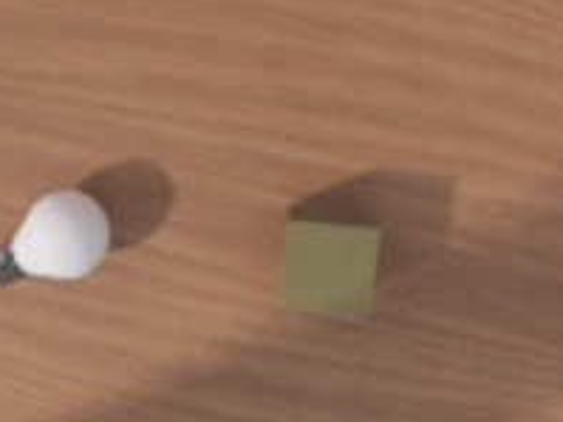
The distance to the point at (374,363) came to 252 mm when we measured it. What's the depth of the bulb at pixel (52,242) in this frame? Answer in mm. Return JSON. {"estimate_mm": 213}
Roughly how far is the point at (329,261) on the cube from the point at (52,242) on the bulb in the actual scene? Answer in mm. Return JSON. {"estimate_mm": 99}
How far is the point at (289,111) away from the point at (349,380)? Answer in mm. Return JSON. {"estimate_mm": 114}
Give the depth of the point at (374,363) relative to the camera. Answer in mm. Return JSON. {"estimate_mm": 252}
